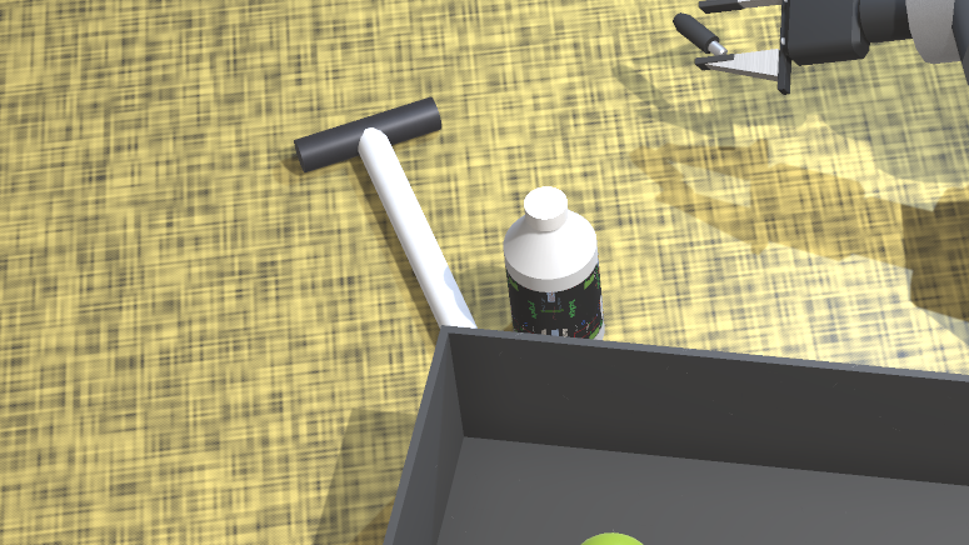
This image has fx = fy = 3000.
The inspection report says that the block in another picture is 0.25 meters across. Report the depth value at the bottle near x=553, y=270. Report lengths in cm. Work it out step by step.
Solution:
True size ≈ 6.5 cm
Edge pixels: (505, 269), (598, 260)
Apparent size = √((598 - 505)² + (269 - 260)²) = 93 px
Distance = focal length × true size / apparent size = 3000 × 6.5 / 93 = 209.7 cm
